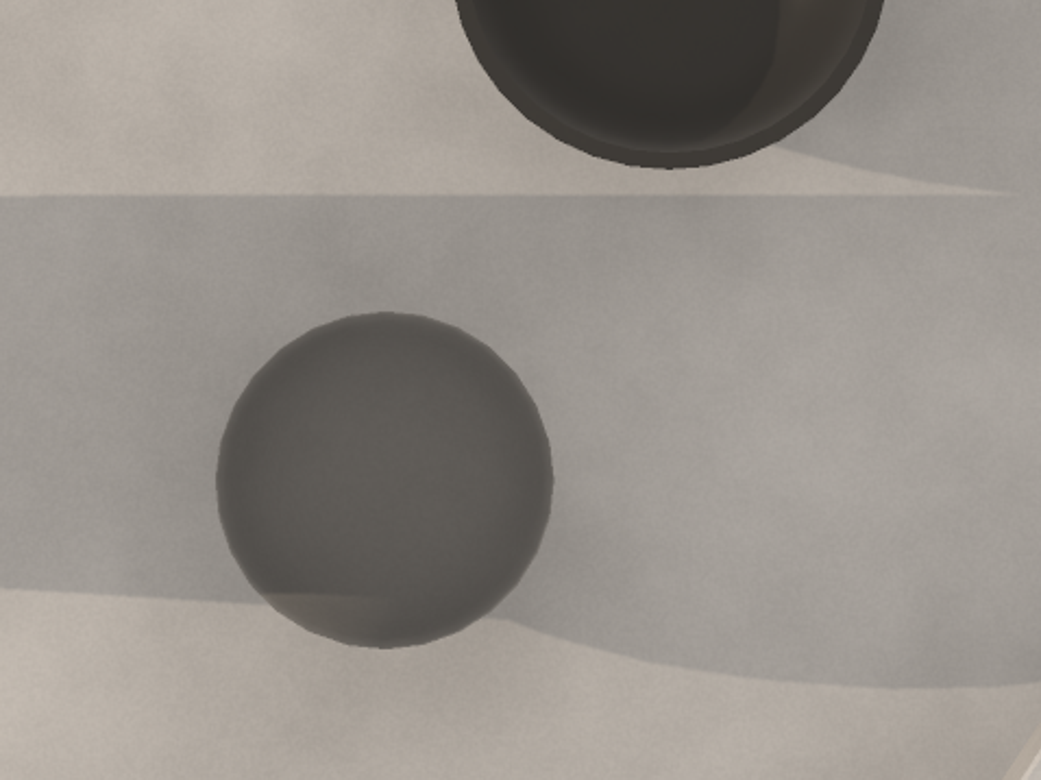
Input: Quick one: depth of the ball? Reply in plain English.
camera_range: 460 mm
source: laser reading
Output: That's 460 mm.
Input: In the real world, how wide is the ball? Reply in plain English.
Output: 53 mm wide.
